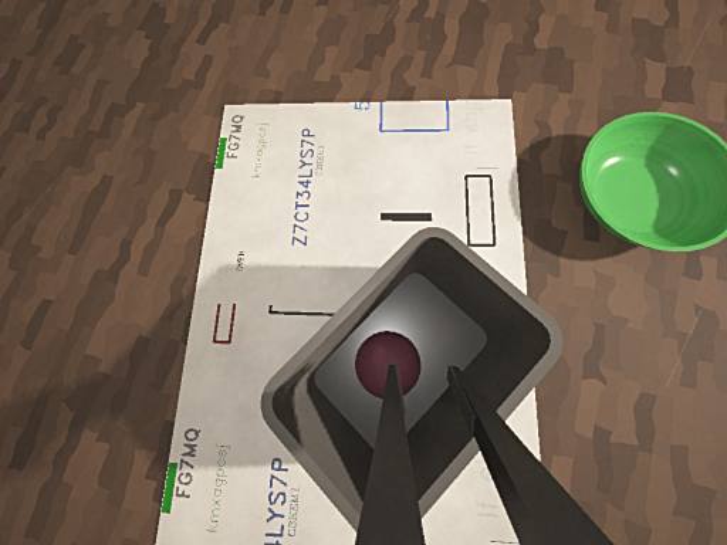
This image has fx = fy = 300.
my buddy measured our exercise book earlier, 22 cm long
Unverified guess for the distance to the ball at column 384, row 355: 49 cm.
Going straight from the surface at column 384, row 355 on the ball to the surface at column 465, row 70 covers 25.7 cm.
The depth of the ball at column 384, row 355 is 17.2 cm.
